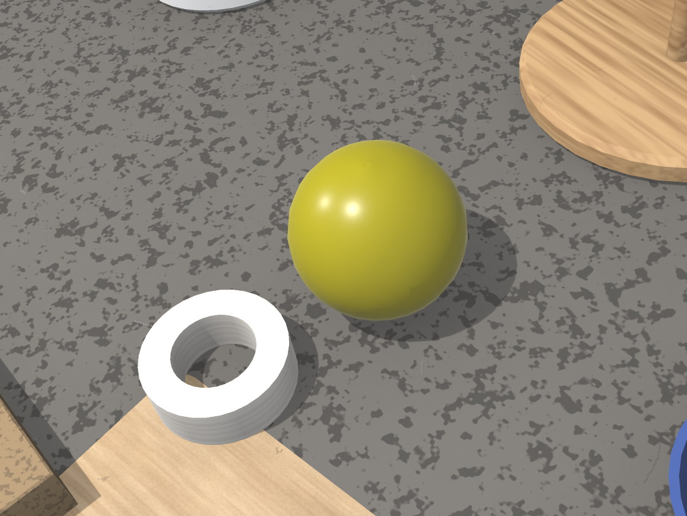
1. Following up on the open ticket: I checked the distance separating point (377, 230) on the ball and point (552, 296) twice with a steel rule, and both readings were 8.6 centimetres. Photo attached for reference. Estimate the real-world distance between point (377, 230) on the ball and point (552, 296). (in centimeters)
8.6 centimetres
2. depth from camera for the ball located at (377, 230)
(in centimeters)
about 29.5 centimetres
